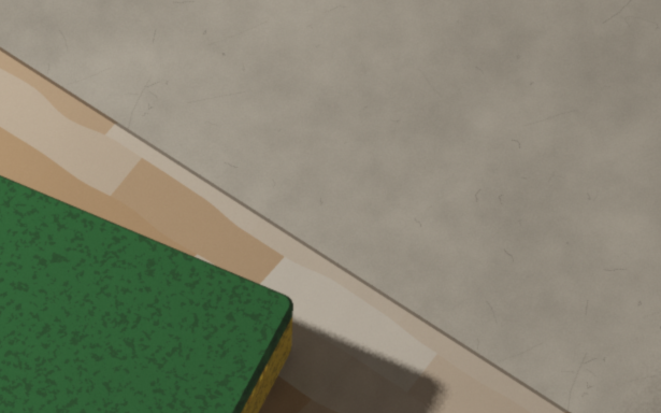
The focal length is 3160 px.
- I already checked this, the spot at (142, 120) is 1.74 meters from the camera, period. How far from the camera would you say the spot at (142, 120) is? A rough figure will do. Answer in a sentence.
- The depth is 1.74 meters.
